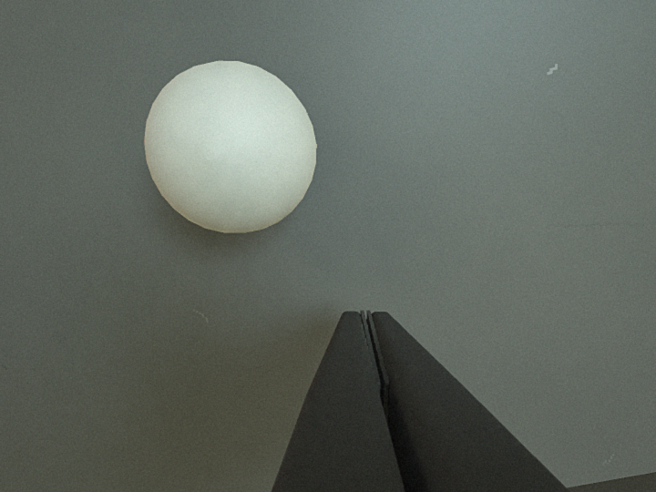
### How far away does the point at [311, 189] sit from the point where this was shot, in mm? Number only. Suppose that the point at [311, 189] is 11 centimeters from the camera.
110

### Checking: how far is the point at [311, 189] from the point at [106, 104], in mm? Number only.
62

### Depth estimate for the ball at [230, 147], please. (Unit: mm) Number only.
70

